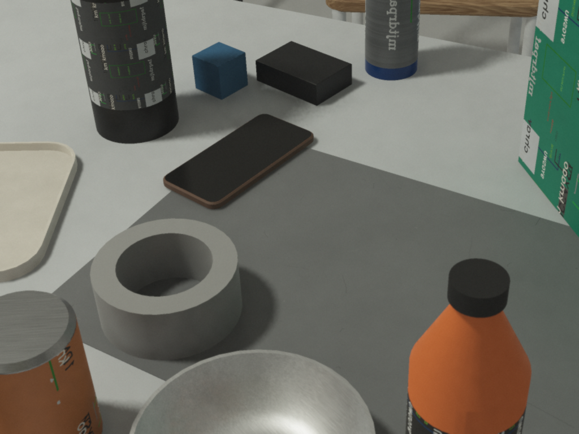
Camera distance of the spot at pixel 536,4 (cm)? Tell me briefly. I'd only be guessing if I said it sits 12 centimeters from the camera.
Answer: Depth: 177.2 centimeters.
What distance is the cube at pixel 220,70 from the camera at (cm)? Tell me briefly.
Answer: 99.2 centimeters from the camera.
